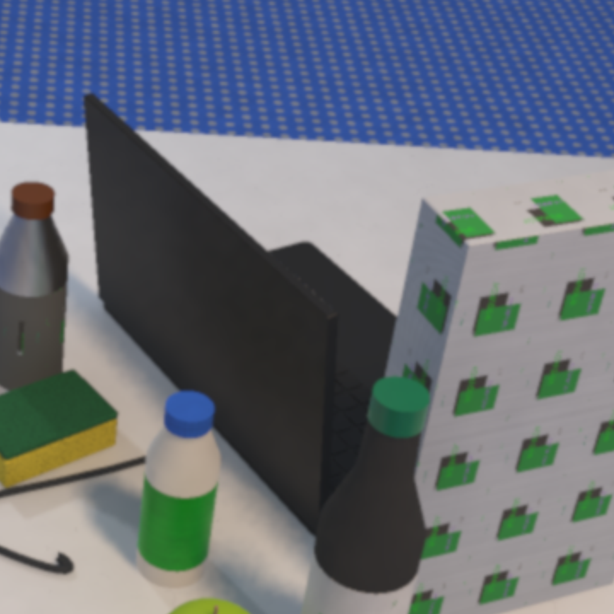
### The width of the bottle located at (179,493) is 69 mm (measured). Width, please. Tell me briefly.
No need to estimate: it's 69 mm.

